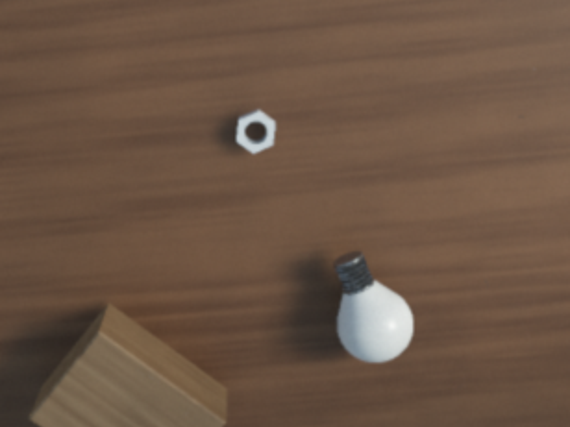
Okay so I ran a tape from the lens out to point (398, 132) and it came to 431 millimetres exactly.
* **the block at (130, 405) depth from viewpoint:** 419 millimetres
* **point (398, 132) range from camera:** 431 millimetres
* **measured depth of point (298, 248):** 442 millimetres
